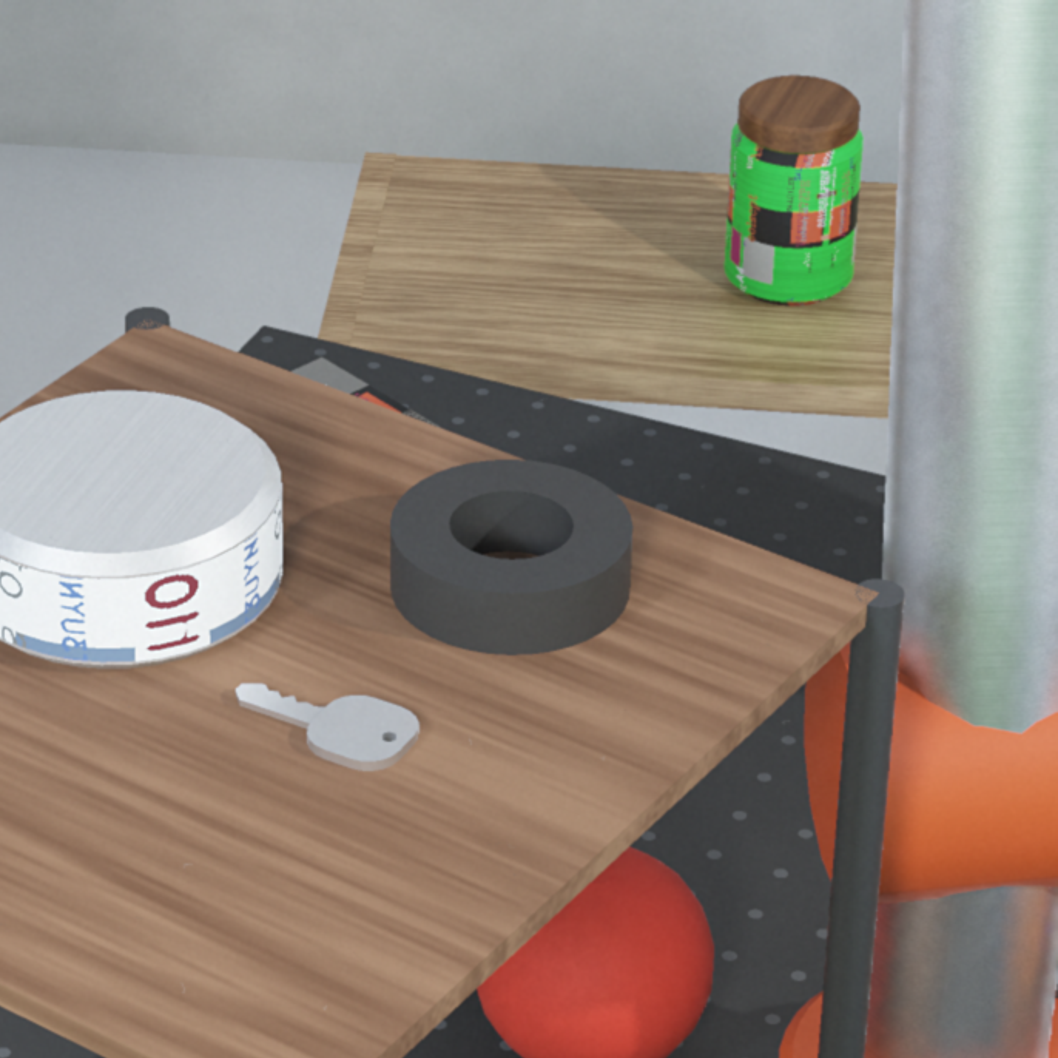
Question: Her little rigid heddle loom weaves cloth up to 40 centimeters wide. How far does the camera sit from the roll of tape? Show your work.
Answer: Real span: about 6.1 cm
Edges: (390, 557), (631, 557)
Span in the image = 631 - 390 = 241 px
Focal length: about 4100 px
Distance = focal length * real span / span in the image = 4100 * 6.1 / 241 = 103.8 cm
